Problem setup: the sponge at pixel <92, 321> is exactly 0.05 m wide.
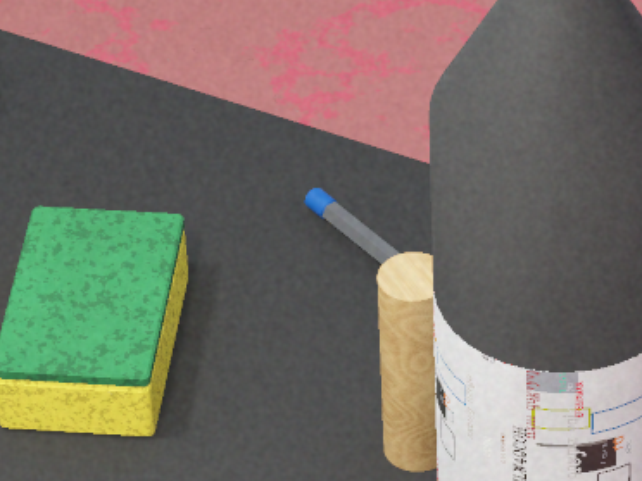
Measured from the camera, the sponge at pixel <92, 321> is 1.16 m away.
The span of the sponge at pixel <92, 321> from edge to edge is 0.05 m.
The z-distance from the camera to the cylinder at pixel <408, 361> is 1.12 m.
